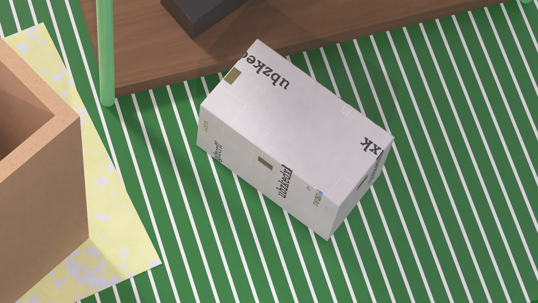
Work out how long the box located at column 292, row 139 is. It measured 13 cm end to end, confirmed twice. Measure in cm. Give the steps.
Real span ≈ 13.0 cm (given)
No estimate is needed, so the answer is 13.0 cm.
